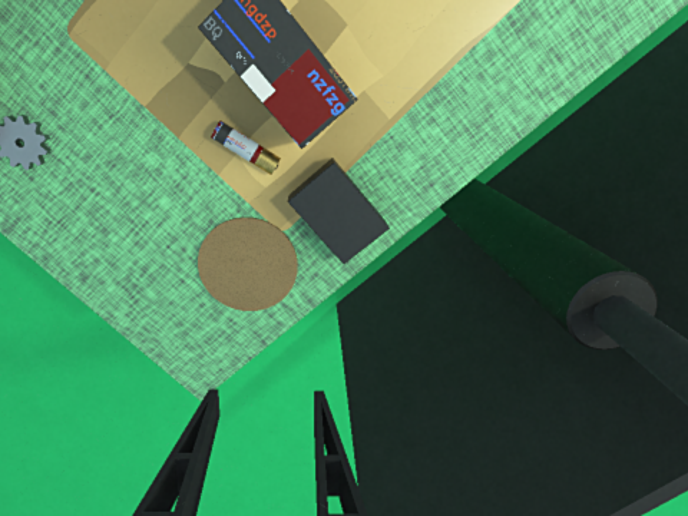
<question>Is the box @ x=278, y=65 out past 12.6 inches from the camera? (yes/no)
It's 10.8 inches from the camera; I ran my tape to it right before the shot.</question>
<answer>No.</answer>
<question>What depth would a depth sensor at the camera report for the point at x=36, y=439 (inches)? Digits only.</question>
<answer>43.4</answer>
